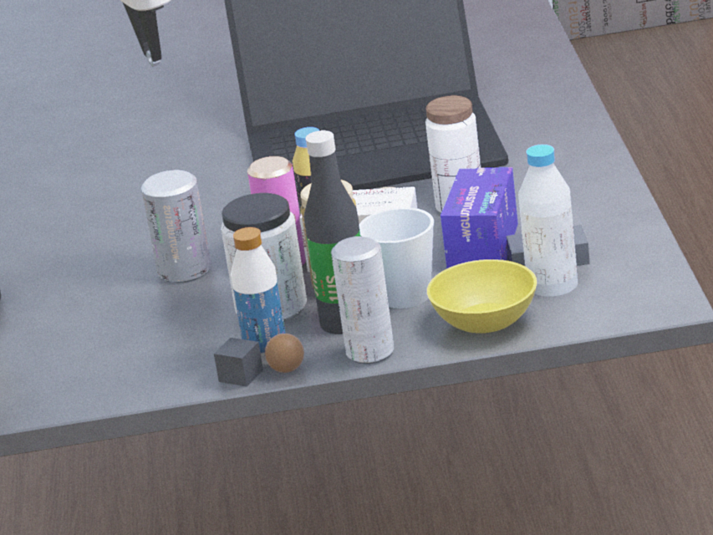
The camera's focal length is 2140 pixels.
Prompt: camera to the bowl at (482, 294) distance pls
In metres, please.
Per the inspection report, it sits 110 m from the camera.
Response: About 2.42 m, going by the photo. Is 110 m a typo?

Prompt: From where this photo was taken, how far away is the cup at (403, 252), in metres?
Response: around 2.4 m

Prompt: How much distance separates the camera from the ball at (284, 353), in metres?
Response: around 2.32 m

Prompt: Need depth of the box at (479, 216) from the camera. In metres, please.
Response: around 2.46 m

